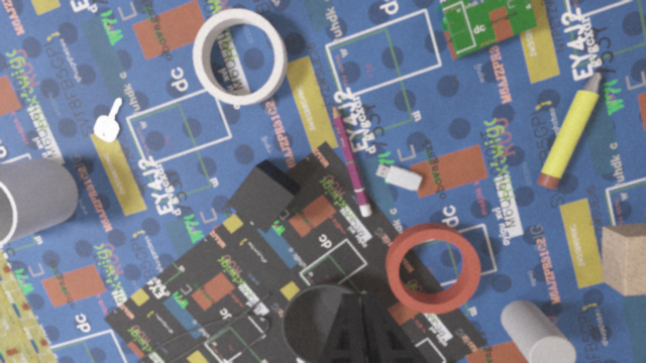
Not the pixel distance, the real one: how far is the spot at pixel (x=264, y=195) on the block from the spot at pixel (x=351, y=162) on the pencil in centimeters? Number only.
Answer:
9.9
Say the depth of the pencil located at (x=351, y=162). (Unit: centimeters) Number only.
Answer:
40
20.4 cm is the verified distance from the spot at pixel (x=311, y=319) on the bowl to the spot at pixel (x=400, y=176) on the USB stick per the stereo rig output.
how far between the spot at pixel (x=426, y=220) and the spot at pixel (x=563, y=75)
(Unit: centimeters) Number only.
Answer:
20.6
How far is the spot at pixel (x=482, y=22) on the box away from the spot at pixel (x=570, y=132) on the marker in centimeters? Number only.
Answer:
14.3
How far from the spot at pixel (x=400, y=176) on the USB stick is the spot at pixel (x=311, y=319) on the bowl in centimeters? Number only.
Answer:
20.4
